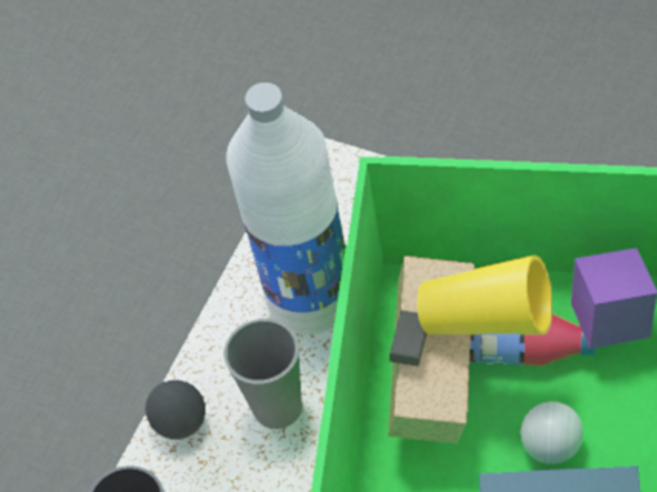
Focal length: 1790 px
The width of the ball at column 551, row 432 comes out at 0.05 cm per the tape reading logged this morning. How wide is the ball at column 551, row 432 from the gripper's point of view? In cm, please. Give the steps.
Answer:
0.05 cm can't be right, so I'll go by the picture.
Distance ~ 162.0 cm
Opposite edges: (522, 432), (582, 432)
Apparent size = 582 - 522 = 60 px
True size = distance * apparent size / focal length = 162.0 * 60 / 1790 = 5.4 cm
